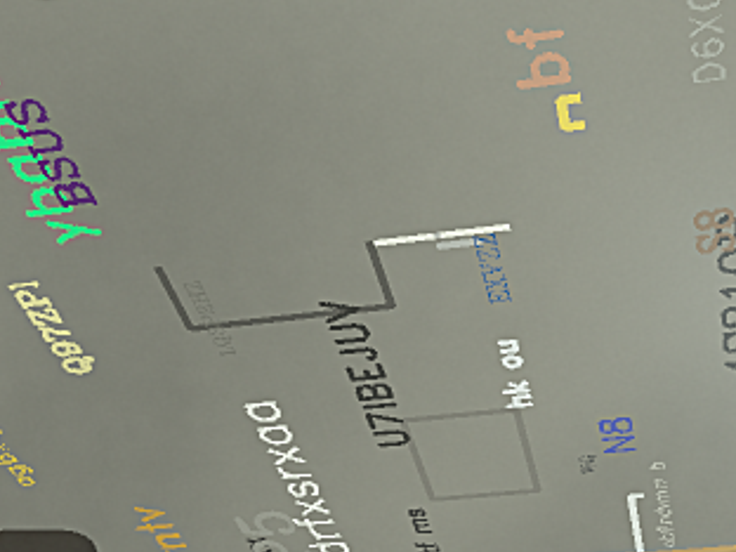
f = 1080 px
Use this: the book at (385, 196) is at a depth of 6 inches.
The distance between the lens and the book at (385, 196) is 6 inches.
